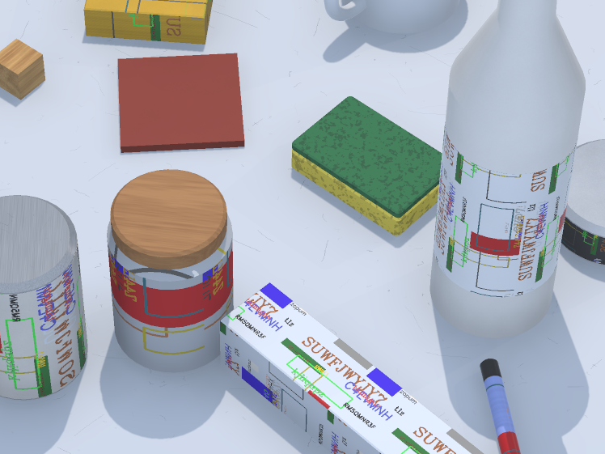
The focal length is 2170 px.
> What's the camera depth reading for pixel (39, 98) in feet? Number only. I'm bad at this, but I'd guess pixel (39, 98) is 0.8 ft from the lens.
4.8
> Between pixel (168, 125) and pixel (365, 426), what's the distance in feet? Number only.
1
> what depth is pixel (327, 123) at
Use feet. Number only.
4.7
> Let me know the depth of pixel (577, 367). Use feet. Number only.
4.4
